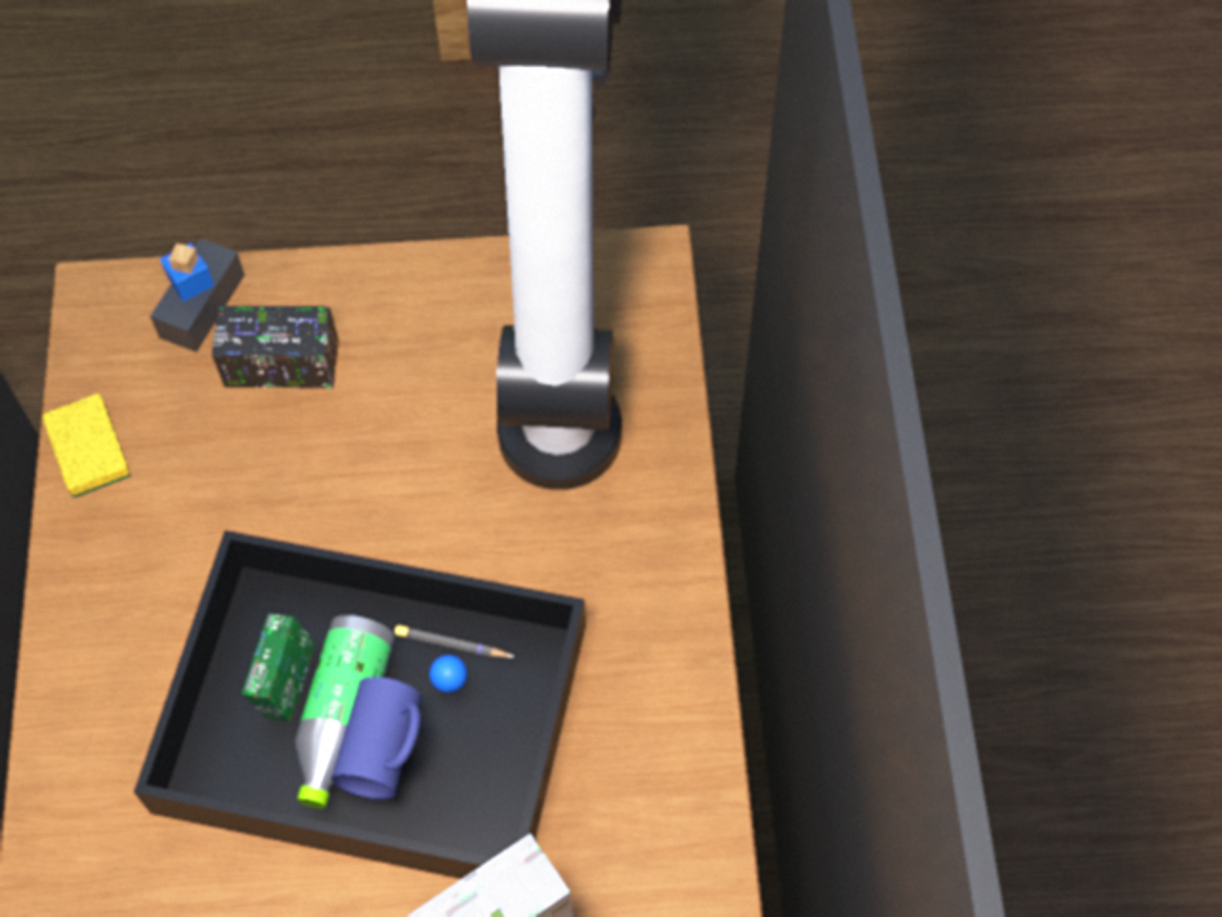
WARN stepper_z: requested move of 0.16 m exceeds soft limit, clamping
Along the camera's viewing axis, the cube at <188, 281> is 2.1 m out.
